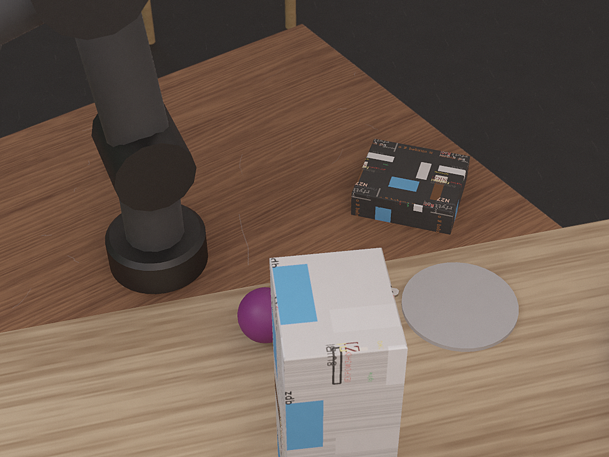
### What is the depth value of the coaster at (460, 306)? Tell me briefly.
Around 0.805 meters.

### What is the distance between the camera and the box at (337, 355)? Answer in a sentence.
It's 0.525 meters away.

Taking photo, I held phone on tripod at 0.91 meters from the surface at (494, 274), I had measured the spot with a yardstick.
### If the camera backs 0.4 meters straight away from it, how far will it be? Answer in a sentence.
That would be 1.31 meters.

